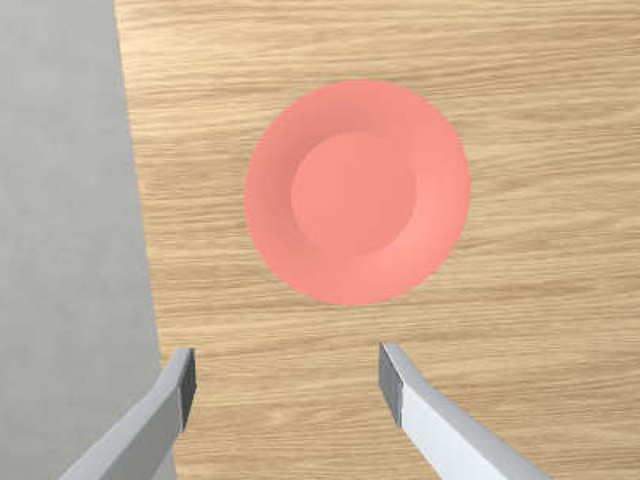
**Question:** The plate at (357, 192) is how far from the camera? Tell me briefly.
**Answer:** The plate at (357, 192) has a depth from the camera of 437 millimeters.

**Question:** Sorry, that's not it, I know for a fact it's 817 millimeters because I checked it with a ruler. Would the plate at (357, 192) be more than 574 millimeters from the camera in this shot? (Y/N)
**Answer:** Y.

